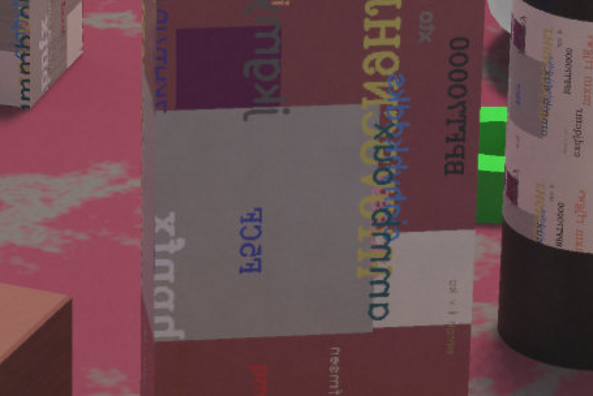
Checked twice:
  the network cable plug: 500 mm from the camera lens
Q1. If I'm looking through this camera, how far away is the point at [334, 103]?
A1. 1024 mm

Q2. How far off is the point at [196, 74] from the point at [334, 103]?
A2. 39 mm

